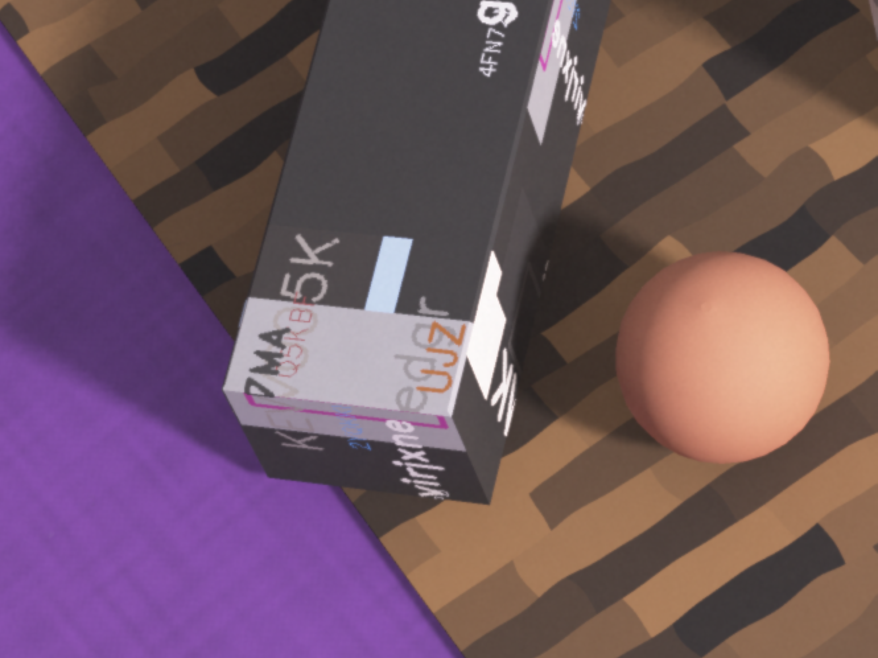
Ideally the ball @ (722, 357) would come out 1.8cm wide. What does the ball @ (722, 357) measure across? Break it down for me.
Distance from the camera ≈ 80.5 cm
Edges: (647, 282), (796, 431)
Size in the image = √((796 − 647)² + (431 − 282)²) = 211 px
Focal length ≈ 4330 px
Actual size = distance from the camera × size in the image / focal length = 80.5 × 211 / 4330 = 3.9 cm
